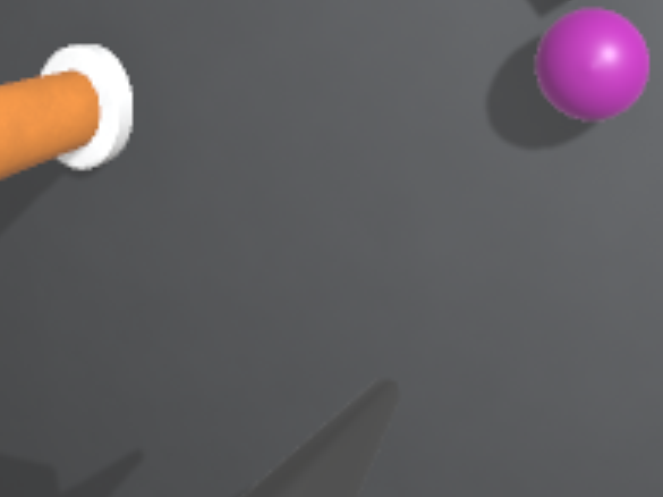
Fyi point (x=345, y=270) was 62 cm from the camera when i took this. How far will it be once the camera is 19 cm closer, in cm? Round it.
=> 43 cm
